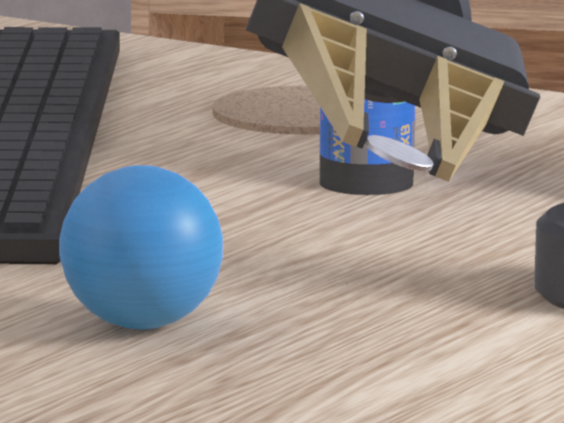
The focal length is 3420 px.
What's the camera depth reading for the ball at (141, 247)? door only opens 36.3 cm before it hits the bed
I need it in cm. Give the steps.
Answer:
Physical span ≈ 6.6 cm
Opposite edges: (62, 227), (220, 266)
Apparent span = sqrt((220 - 62)^2 + (266 - 227)^2) = 163 px
Distance from the camera = focal length * physical span / apparent span = 3420 * 6.6 / 163 = 138.5 cm
